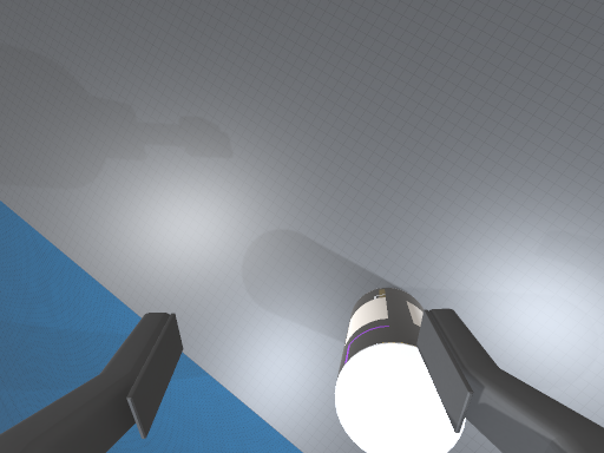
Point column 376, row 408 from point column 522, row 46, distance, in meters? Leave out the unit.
0.279
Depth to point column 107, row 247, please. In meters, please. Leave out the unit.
0.342
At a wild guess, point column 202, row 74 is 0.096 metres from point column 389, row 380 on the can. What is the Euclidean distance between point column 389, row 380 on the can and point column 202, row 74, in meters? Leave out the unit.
0.302
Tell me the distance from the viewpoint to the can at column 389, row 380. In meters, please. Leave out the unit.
0.161
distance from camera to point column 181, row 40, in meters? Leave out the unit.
0.307
